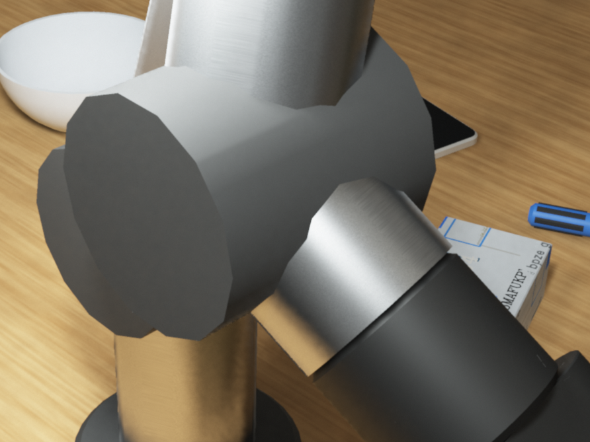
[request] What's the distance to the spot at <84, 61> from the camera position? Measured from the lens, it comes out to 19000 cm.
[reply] That 19000 cm doesn't fit this picture. I'd estimate 109.6 cm.
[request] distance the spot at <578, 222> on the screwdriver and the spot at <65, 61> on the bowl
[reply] 43.3 cm
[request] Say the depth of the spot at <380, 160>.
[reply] 47.3 cm
